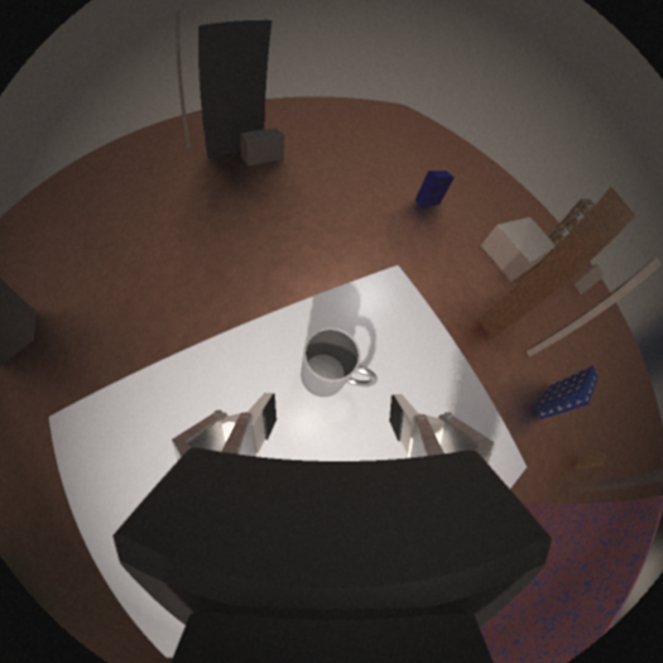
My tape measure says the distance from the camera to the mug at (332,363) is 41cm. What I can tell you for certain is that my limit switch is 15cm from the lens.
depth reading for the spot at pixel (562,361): 135.4cm
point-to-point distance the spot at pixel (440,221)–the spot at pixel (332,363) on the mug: 182.9cm
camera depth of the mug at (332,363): 41cm
